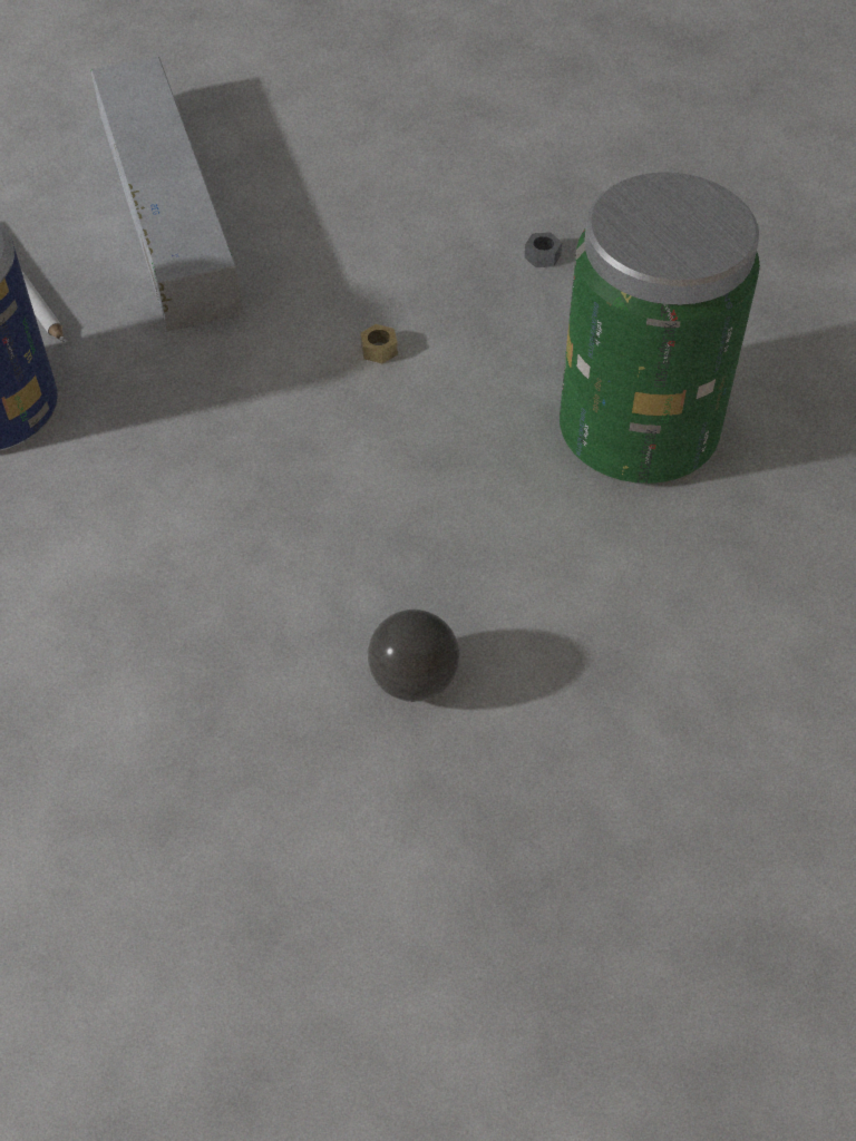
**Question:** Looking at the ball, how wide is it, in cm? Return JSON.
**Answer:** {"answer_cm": 4.1}

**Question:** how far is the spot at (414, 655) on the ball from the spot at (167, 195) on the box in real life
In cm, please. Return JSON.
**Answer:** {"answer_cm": 35.4}

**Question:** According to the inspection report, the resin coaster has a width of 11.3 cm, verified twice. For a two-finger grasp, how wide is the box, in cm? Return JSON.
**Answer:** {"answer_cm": 4.7}

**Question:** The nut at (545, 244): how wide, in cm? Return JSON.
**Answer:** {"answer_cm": 2.1}

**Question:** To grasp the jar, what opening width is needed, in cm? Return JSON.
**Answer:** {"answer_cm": 8.4}

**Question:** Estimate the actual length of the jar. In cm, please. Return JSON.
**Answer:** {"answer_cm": 15.6}

